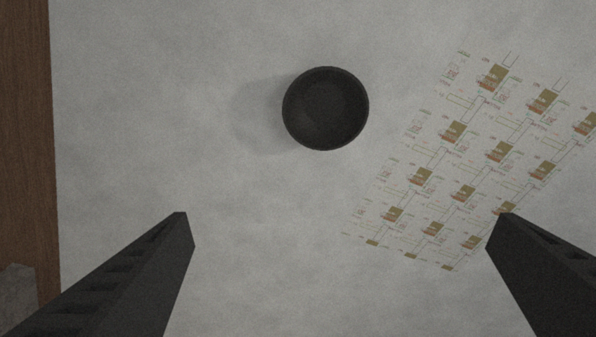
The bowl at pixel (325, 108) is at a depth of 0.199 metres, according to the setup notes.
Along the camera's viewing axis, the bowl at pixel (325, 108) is 0.199 metres out.
